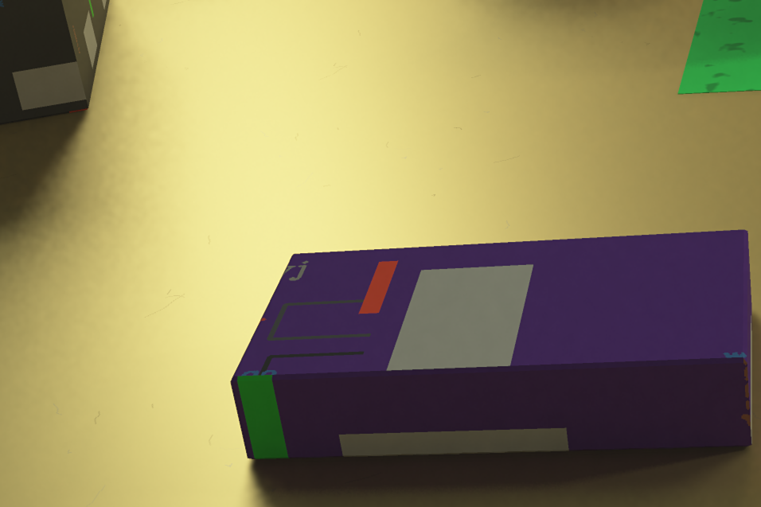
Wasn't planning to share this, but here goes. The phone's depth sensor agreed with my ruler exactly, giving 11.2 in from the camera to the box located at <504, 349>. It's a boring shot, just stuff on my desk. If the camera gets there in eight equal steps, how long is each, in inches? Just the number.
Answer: 1.4
